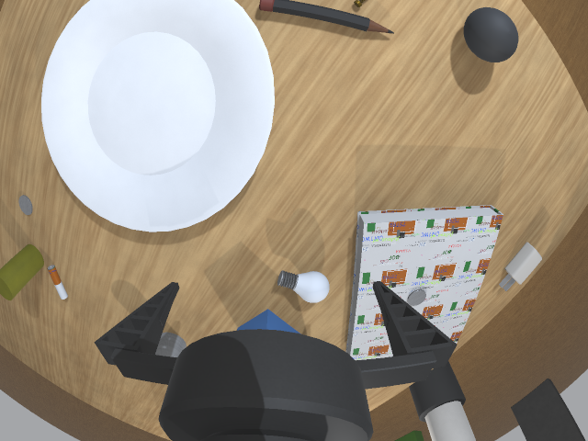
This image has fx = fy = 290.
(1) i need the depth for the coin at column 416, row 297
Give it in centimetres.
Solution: 24.4 centimeters
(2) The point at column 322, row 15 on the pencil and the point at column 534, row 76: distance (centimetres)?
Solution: 19.8 centimeters
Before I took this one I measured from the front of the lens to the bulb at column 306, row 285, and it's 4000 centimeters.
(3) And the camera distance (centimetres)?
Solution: That 4000 centimeters doesn't fit this picture. I'd estimate 23.3 centimeters.
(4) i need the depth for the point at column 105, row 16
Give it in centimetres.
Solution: 14 centimeters
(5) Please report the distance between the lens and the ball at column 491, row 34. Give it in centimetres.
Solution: 13.2 centimeters
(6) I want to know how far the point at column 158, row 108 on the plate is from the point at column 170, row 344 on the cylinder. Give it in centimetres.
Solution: 23.9 centimeters
